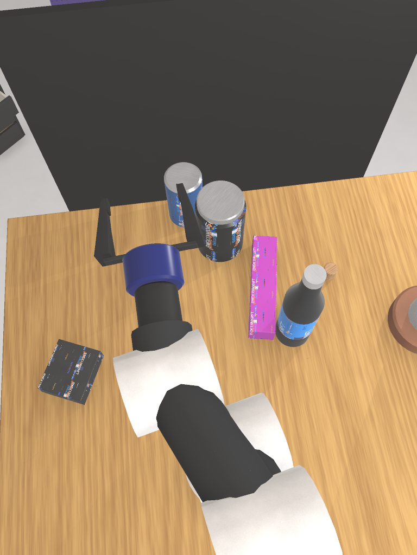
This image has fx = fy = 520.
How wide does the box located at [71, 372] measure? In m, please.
0.08 m
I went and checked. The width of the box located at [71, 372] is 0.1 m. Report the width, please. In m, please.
0.1 m
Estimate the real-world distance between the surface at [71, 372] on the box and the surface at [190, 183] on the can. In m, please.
0.466 m
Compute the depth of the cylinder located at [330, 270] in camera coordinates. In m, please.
1.162 m
